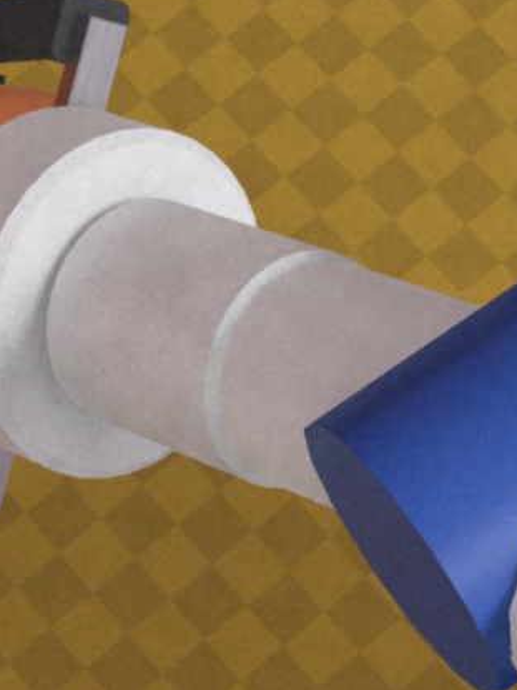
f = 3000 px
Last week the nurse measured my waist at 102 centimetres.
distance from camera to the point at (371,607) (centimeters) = 193
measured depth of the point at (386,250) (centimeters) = 201
